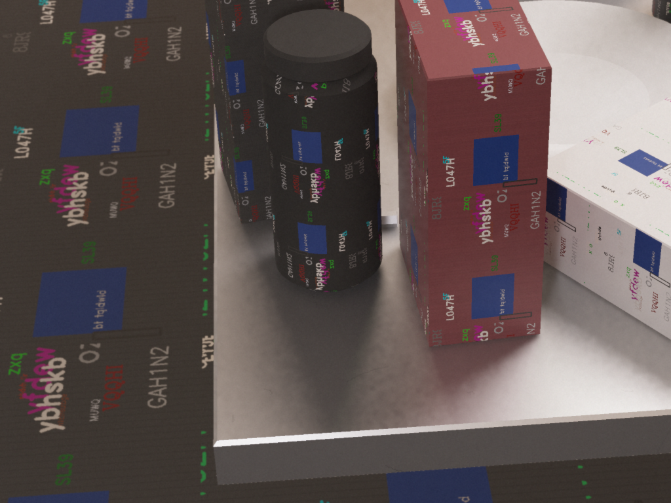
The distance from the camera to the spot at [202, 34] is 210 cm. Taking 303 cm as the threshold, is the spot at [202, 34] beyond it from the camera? no
